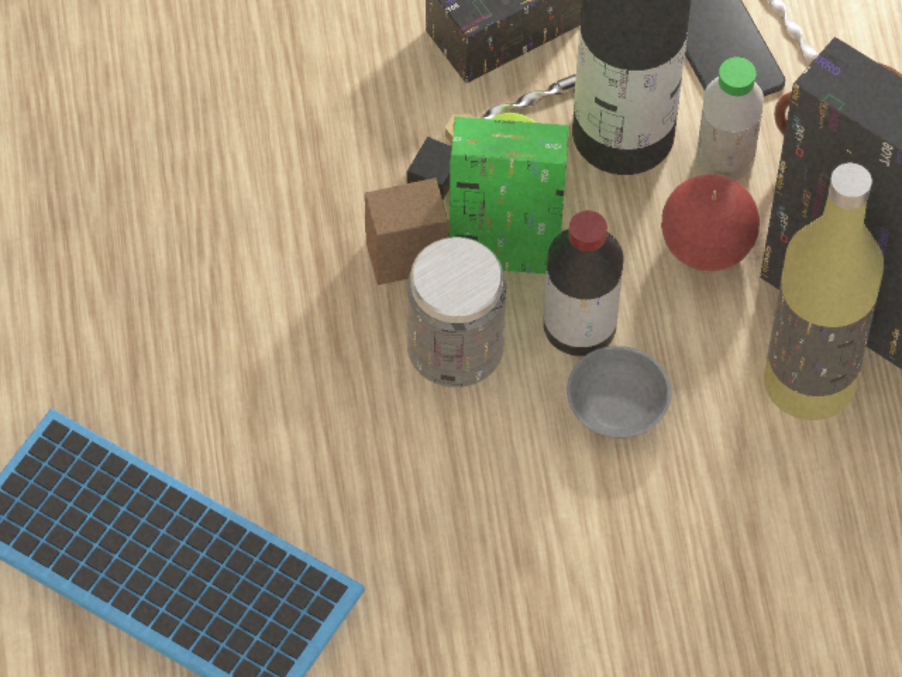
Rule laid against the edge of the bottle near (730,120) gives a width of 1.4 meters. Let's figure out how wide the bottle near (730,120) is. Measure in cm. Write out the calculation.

1.4 meters can't be right, so I'll go by the picture.
Depth ≈ 279.5 cm
Edges: (703, 114), (760, 122)
Apparent size = √((760 − 703)² + (122 − 114)²) = 58 px
Focal length ≈ 3380 px
Actual size = depth × apparent size / focal length = 279.5 × 58 / 3380 = 4.8 cm
